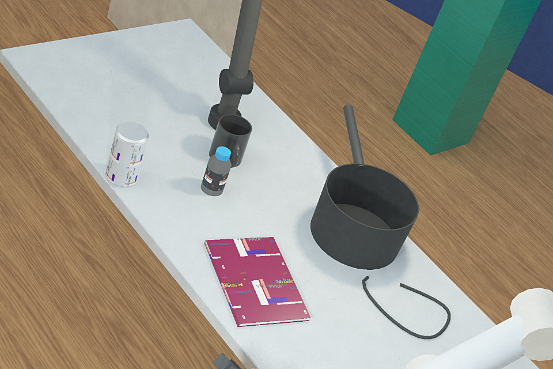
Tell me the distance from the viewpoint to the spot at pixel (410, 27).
4.43 m
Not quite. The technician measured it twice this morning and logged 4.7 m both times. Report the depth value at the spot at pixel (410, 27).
4.7 m
